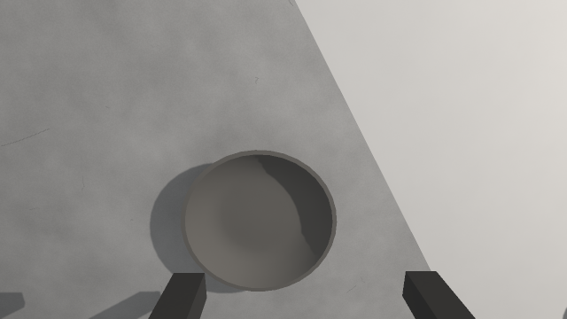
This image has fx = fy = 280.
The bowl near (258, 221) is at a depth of 20.5 cm.
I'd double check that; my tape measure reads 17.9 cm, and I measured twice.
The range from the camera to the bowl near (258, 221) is 17.9 cm.
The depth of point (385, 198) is 18.3 cm.
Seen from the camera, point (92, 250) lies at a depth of 18.3 cm.
